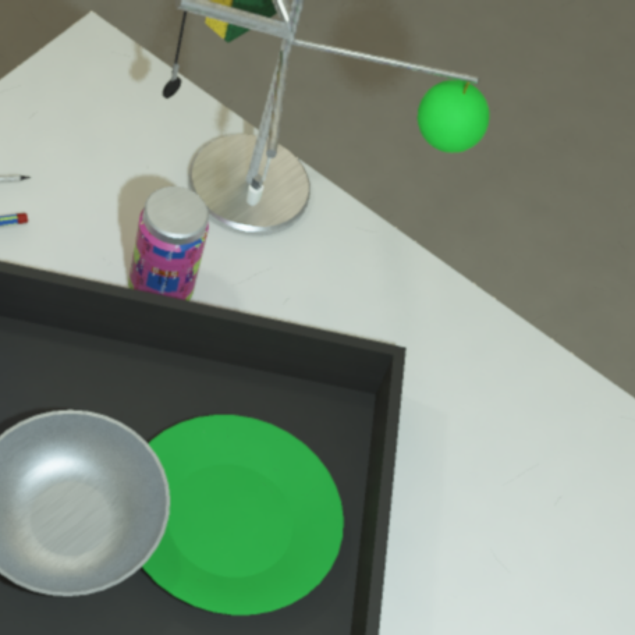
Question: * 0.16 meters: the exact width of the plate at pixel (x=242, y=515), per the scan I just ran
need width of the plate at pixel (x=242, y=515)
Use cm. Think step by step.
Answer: Actual size = 16.0 cm (given)
No estimate is needed, so the answer is 16.0 cm.
